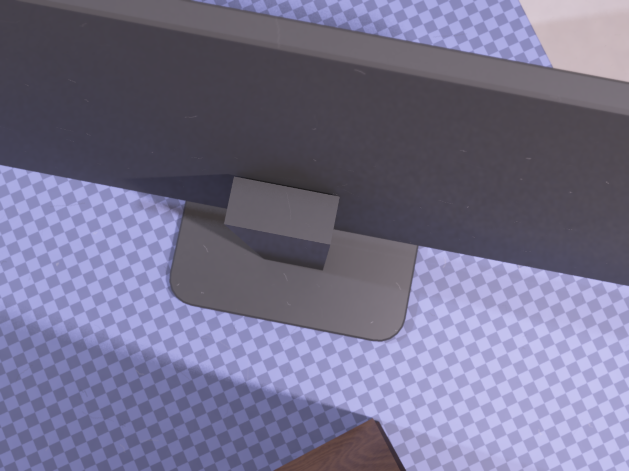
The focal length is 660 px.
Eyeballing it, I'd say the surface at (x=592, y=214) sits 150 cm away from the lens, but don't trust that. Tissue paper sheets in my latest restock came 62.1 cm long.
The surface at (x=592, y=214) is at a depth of 26.7 cm.
